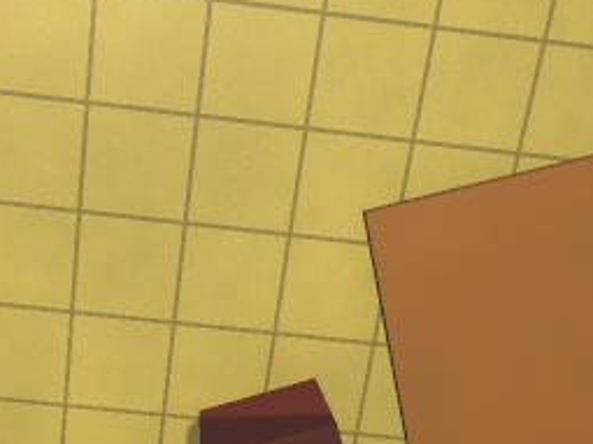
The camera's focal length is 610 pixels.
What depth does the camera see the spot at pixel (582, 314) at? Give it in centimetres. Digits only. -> 16
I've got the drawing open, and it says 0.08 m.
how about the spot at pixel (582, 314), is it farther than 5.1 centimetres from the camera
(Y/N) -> Y
